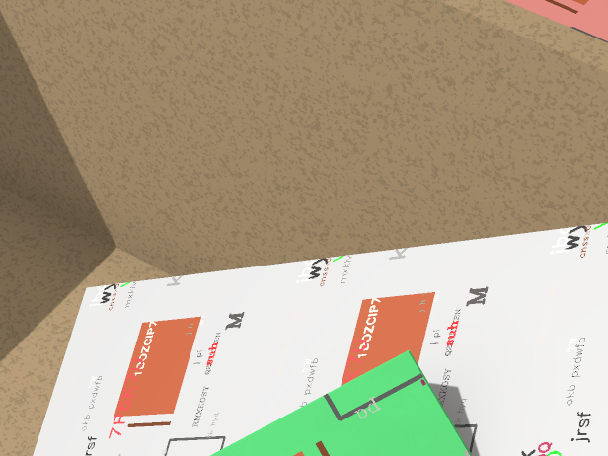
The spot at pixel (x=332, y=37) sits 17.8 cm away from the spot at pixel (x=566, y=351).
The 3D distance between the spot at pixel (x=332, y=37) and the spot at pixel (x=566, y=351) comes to 17.8 cm.
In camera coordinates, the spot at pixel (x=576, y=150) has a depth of 72.1 cm.
